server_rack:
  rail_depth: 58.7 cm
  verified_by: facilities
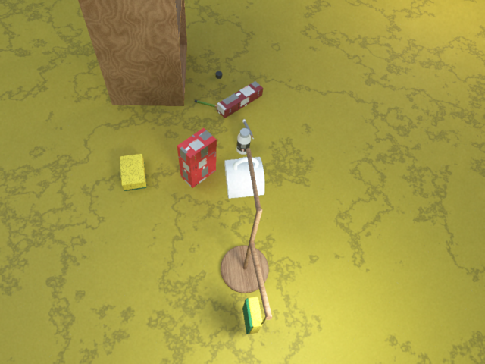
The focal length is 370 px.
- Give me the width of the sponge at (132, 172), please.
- 7 cm
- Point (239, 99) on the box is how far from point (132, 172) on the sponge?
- 45.5 cm
